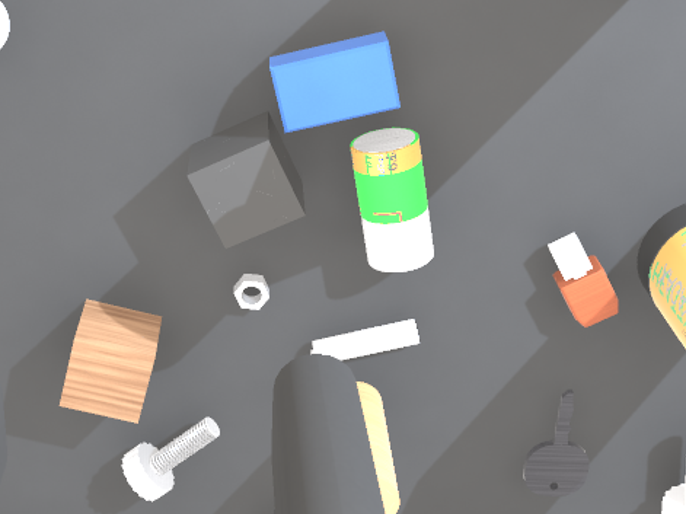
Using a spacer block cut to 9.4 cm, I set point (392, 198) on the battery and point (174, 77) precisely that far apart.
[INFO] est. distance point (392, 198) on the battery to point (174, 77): 9.4 cm
